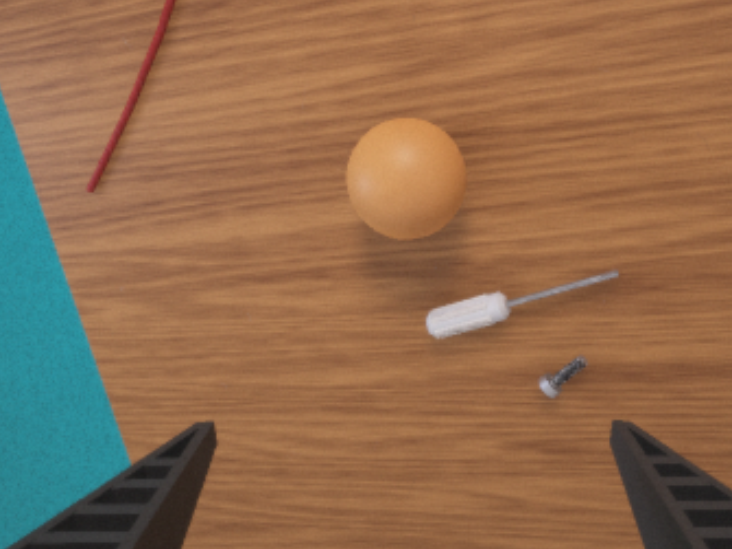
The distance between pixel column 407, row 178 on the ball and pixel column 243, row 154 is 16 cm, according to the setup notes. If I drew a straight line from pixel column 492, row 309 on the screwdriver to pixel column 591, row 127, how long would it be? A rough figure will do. 13 cm.
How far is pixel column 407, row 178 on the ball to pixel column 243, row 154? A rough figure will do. 16 cm.
